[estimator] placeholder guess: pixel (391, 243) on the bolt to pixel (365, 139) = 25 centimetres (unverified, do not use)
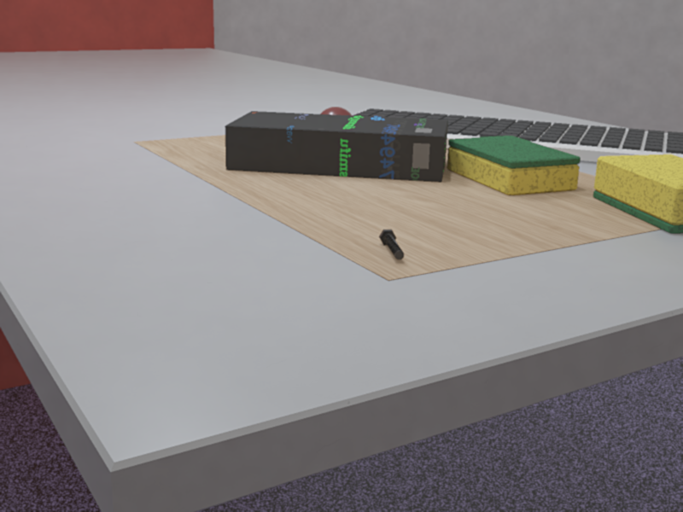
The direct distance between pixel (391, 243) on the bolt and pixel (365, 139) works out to 20 centimetres.
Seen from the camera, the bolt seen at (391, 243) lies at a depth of 49 centimetres.
